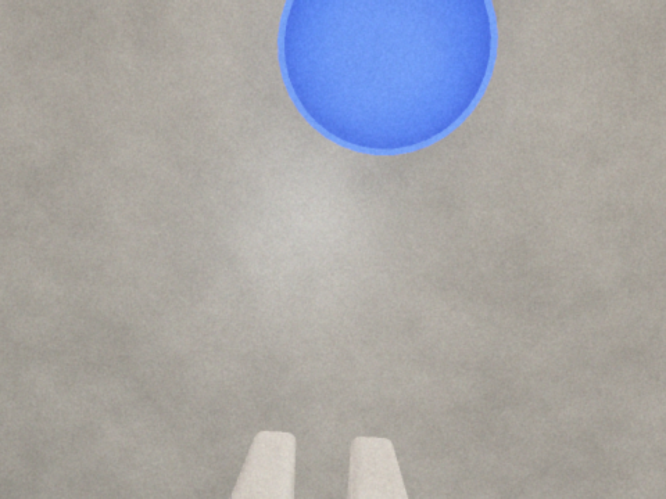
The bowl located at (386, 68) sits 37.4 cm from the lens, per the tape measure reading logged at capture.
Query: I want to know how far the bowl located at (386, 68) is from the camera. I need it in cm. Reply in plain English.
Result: The z-distance from the camera to the bowl located at (386, 68) is 37.4 cm.
